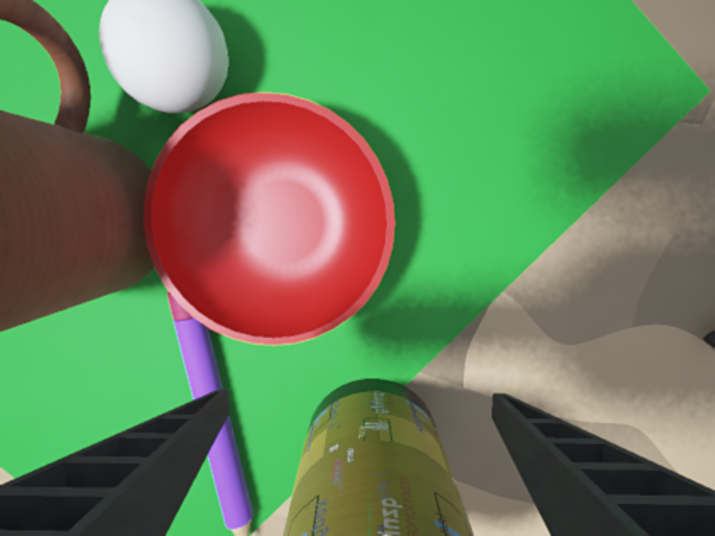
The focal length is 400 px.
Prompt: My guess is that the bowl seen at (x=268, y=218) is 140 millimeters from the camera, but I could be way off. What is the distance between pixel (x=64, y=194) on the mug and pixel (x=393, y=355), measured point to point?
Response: They're about 148 millimeters apart.

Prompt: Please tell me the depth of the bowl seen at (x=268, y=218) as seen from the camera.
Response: 185 millimeters or so.

